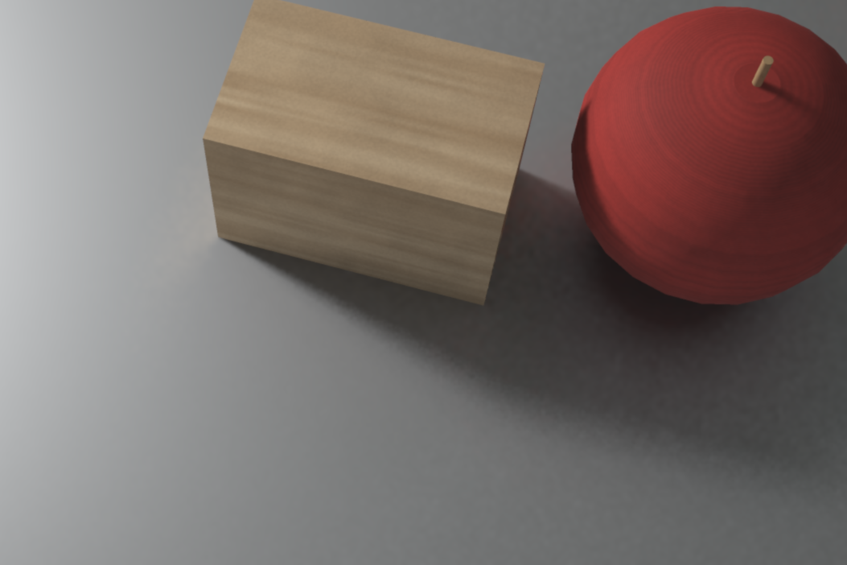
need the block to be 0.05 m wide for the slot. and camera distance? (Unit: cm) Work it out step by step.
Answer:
True size ≈ 8.1 cm
Edges: (214, 107), (514, 184)
Size in the image = √((514 − 214)² + (184 − 107)²) = 310 px
Focal length ≈ 1460 px
Distance = focal length × true size ÷ size in the image = 1460 × 8.1 ÷ 310 = 38.1 cm
